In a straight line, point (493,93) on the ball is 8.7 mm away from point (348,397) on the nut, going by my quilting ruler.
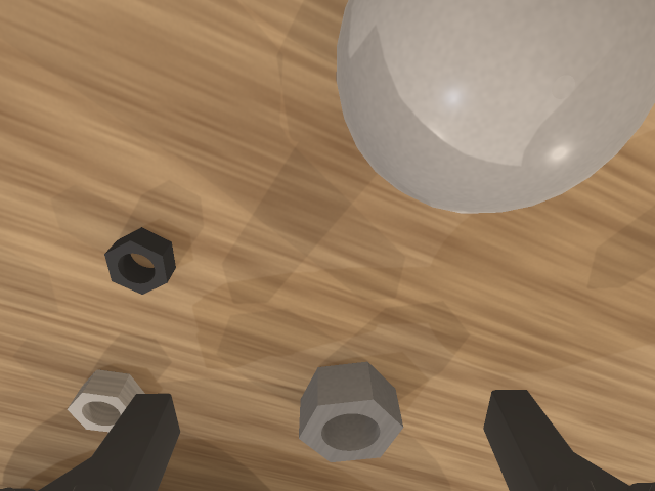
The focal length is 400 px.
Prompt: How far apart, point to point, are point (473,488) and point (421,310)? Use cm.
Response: 9.1 cm

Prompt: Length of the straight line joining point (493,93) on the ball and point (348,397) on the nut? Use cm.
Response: I think there's been a mix-up: it looks like 8.7 cm, not 8.7 mm.

